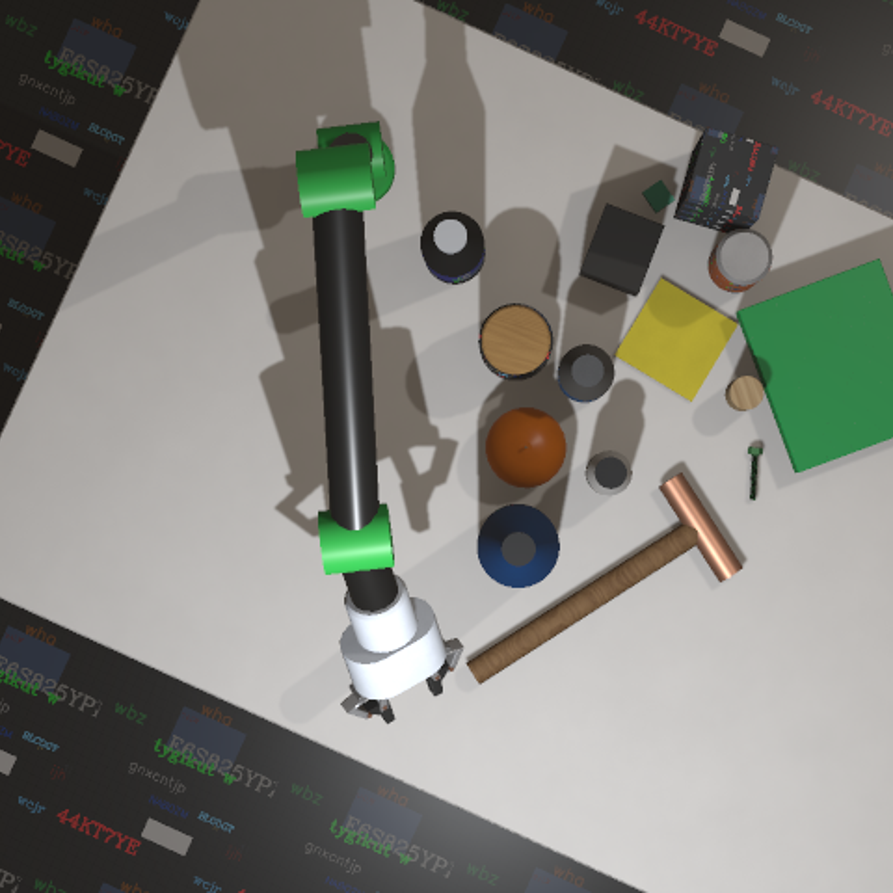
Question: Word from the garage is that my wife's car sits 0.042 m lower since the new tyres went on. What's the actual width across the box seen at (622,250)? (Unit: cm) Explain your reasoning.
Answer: Depth ≈ 311.5 cm
Endpoints: (592, 239), (649, 261)
Span in the image = √((649 - 592)² + (261 - 239)²) = 61 px
Focal length ≈ 3270 px
Real span = depth × span in the image / focal length = 311.5 × 61 / 3270 = 5.8 cm
